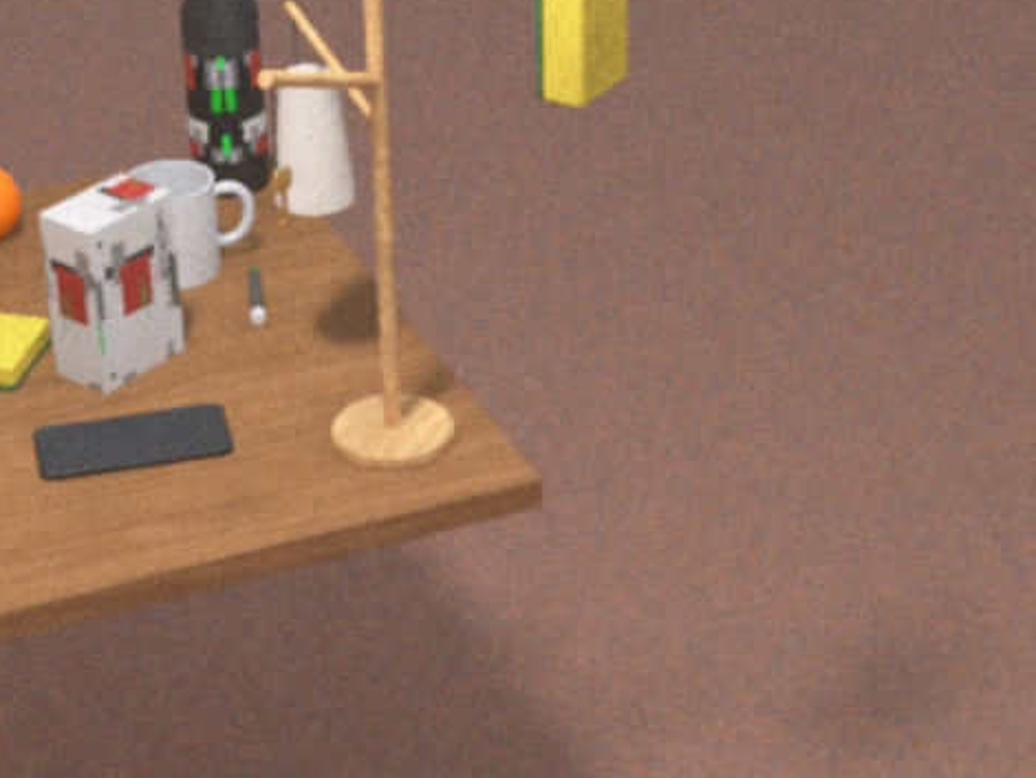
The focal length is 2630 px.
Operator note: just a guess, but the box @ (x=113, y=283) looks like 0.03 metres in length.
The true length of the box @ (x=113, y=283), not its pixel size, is 0.17 metres.
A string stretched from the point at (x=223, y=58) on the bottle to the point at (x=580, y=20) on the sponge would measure 0.6 metres.
